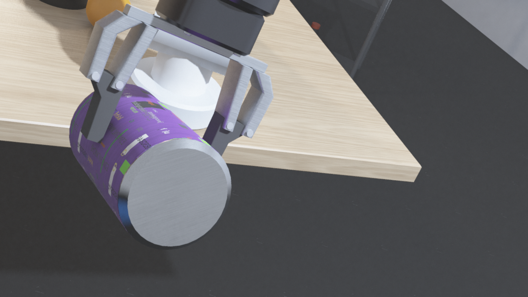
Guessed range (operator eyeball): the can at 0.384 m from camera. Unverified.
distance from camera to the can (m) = 0.46
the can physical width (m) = 0.064
